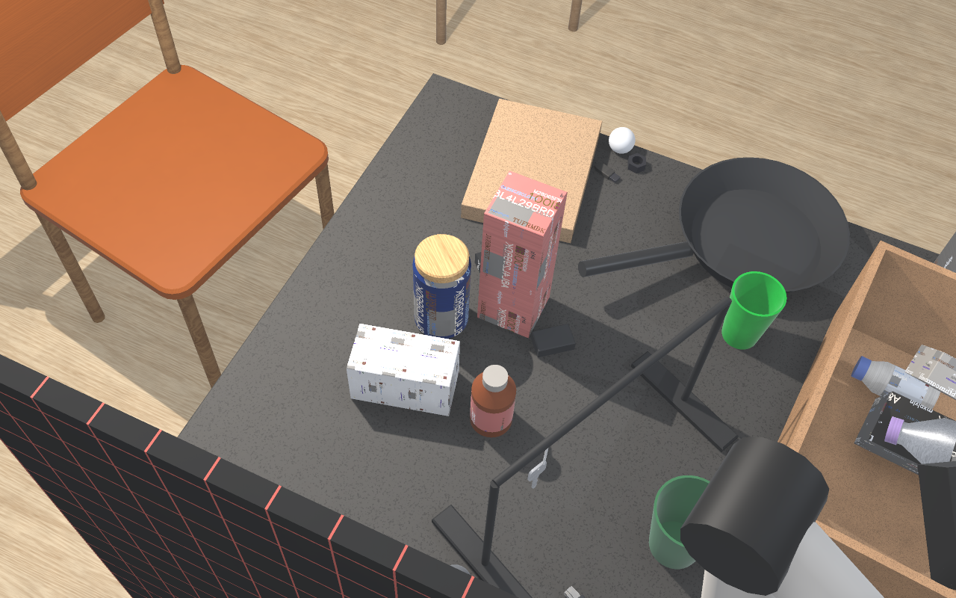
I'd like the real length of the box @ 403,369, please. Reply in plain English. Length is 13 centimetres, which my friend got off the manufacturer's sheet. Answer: The overall length of the box @ 403,369 works out to 13 centimetres.
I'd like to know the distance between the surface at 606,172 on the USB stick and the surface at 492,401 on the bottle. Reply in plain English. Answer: The vector from the surface at 606,172 on the USB stick to the surface at 492,401 on the bottle has a length of 45.7 centimetres.
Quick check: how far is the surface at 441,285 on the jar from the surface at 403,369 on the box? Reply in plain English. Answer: The surface at 441,285 on the jar and the surface at 403,369 on the box are 10.9 centimetres apart.
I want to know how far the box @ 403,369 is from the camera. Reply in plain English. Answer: The box @ 403,369 has a depth from the camera of 116.8 centimetres.
